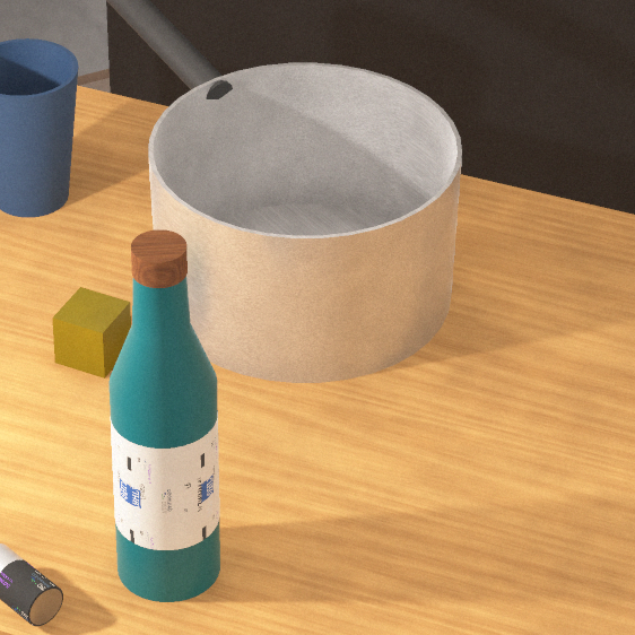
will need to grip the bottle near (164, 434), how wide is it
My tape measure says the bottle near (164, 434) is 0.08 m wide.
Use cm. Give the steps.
Physical span ≈ 8.0 cm (your figure)
So the width is 8.0 cm.
